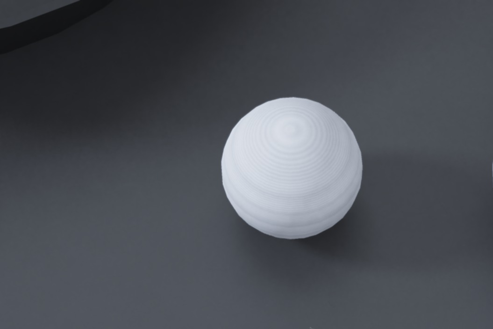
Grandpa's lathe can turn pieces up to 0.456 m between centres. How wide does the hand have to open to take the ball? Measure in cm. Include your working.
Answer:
Depth ≈ 63.3 cm
Endpoints: (229, 136), (354, 199)
Size in pixels = √((354 − 229)² + (199 − 136)²) = 140 px
Focal length ≈ 2270 px
Real size = depth × size in pixels ÷ focal length = 63.3 × 140 ÷ 2270 = 3.9 cm
